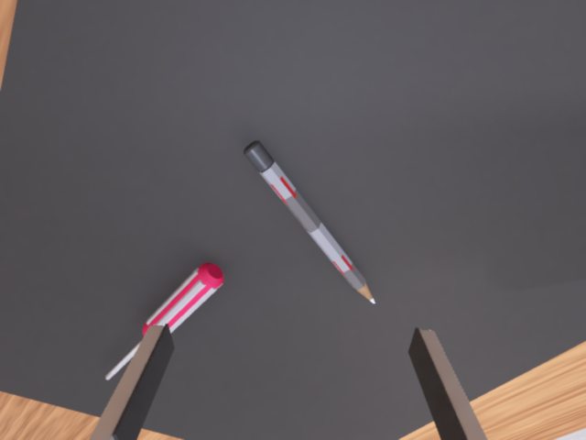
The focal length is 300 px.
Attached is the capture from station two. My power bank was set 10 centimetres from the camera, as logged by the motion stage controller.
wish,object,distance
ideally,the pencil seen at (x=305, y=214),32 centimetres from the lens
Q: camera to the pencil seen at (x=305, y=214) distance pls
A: 16 centimetres
